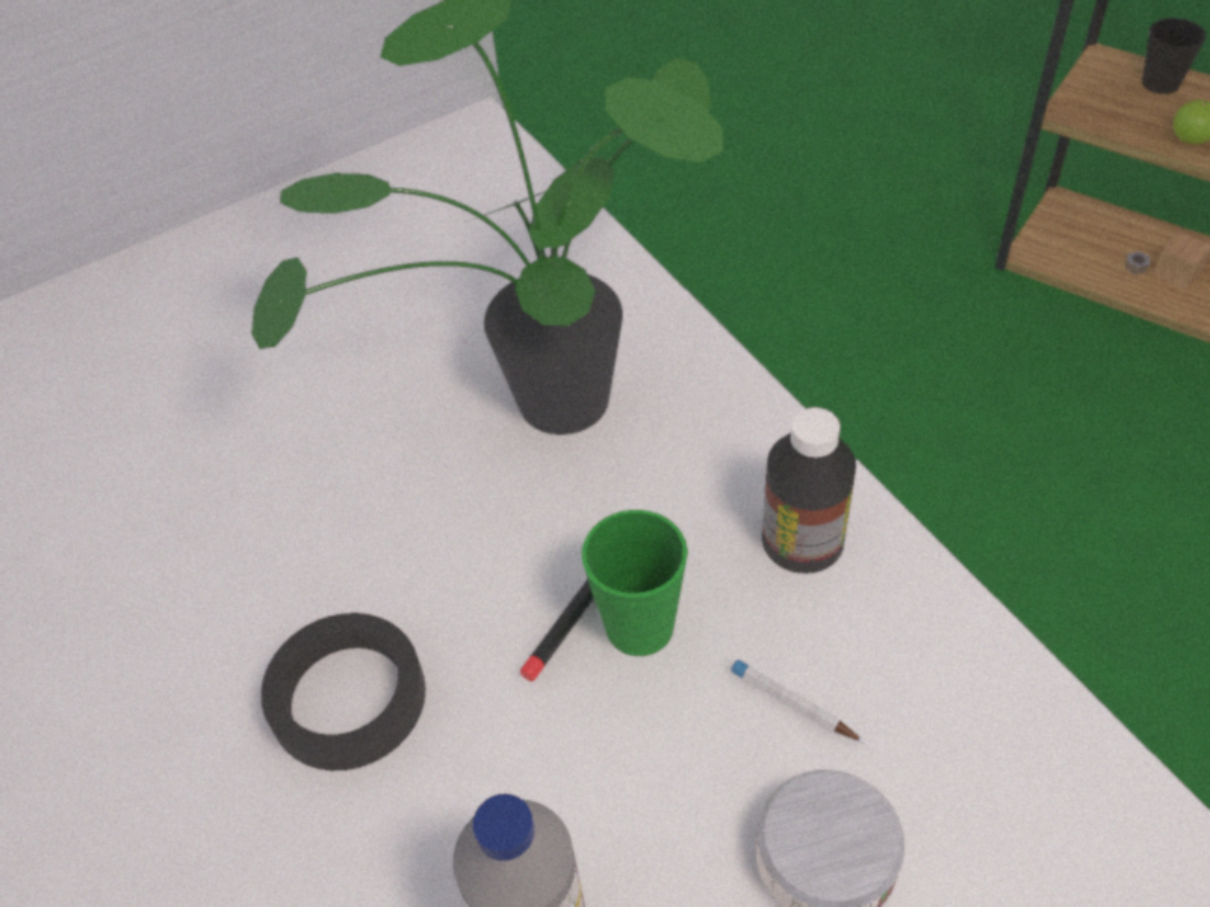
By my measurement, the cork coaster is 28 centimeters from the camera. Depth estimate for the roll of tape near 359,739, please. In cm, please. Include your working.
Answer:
Actual size ≈ 10.2 cm
Edge pixels: (271, 728), (416, 656)
Size in the image = √((416 − 271)² + (728 − 656)²) = 162 px
Focal length ≈ 1250 px
Depth = focal length × actual size / size in the image = 1250 × 10.2 / 162 = 78.7 cm
